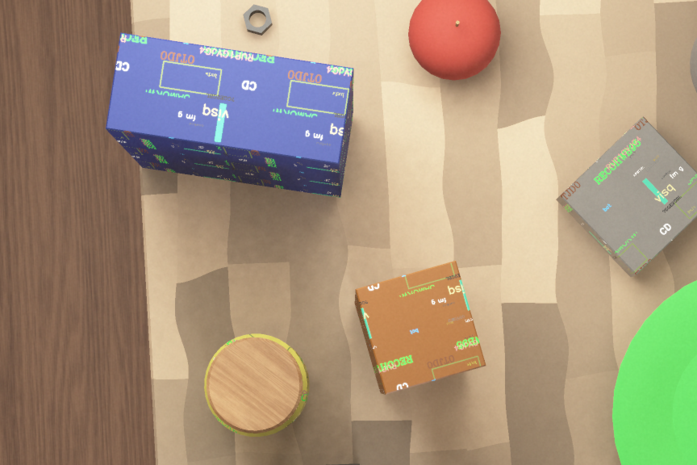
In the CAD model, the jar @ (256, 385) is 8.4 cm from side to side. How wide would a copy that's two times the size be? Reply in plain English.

It works out to 16.8 cm.

